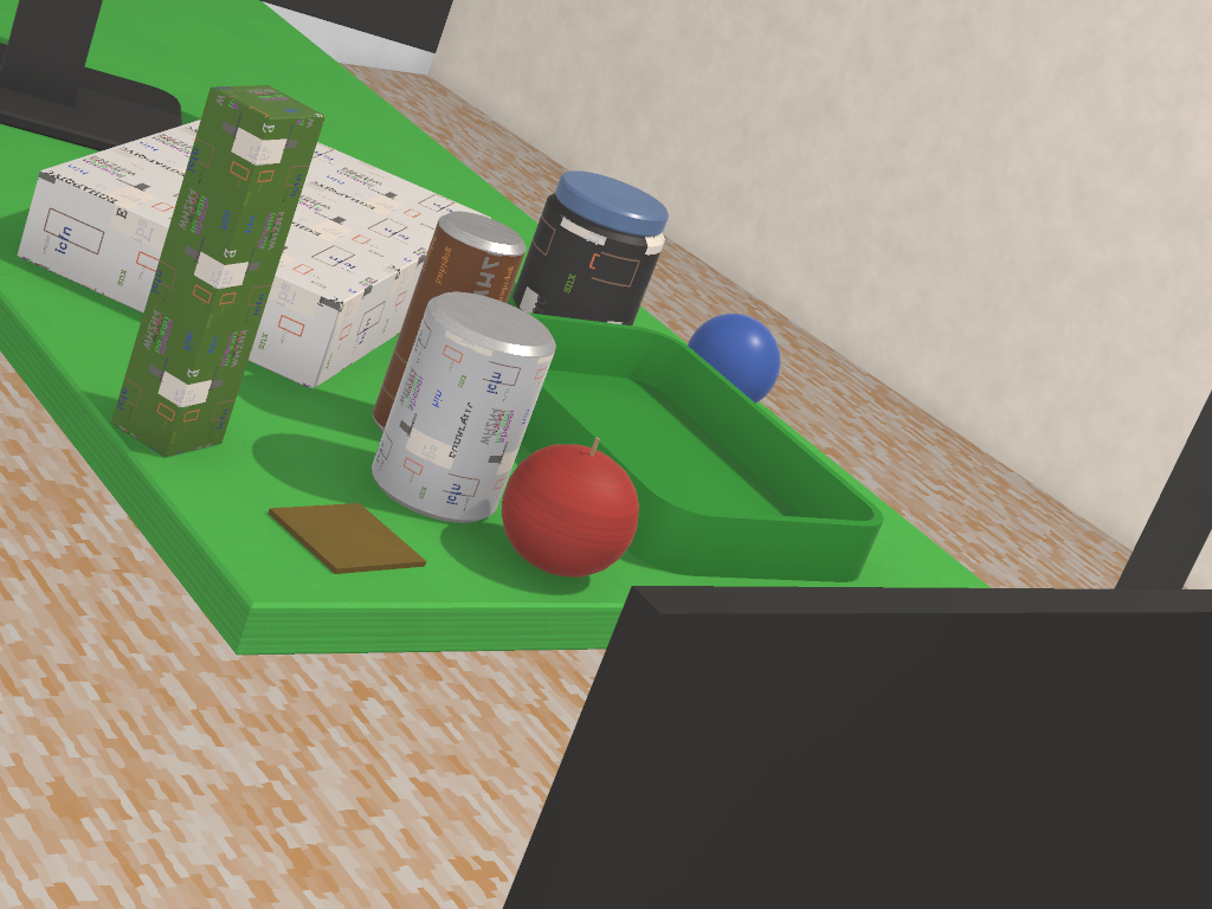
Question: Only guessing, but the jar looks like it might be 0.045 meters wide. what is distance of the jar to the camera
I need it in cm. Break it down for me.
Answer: Physical size ~ 8.6 cm
Opposite edges: (536, 233), (651, 274)
Size in pixels = sqrt((651 - 536)**2 + (274 - 233)**2) = 122 px
Focal length ~ 2260 px
Depth = focal length * physical size / size in pixels = 2260 * 8.6 / 122 = 159.3 cm
